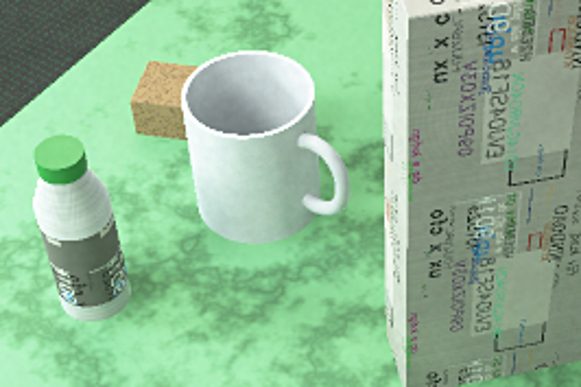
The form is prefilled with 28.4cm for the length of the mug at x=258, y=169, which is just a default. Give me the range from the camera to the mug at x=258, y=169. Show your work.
True size ≈ 12.9 cm
Opposite edges: (221, 58), (290, 235)
Size in pixels = √((290 - 221)² + (235 - 58)²) = 190 px
Focal length ≈ 1360 px
Distance = focal length · true size / size in pixels = 1360 · 12.9 / 190 = 92.3 cm
